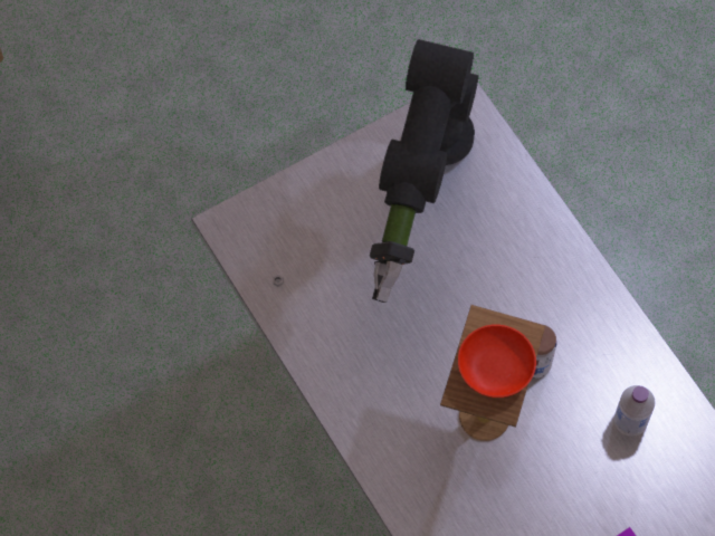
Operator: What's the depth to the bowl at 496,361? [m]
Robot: 3.5 meters
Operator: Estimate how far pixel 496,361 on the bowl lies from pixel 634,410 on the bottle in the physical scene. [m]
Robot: 0.32 meters
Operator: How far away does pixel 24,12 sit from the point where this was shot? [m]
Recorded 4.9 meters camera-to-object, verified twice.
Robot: 4.9 meters
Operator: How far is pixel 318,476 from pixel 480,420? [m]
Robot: 0.77 meters
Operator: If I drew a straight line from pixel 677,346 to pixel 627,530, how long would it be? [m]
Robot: 1.01 meters
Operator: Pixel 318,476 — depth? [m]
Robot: 4.39 meters
